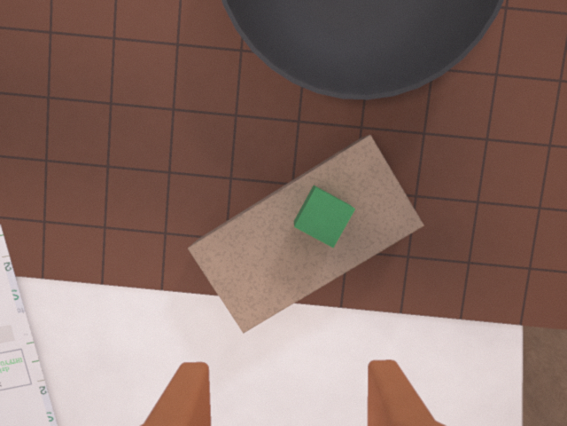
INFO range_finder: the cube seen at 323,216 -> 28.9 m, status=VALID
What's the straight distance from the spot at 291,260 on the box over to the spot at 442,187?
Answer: Roughly 13.4 centimeters
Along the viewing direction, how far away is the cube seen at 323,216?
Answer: About 28.9 centimeters, going by the photo. Is 28.9 m a typo?
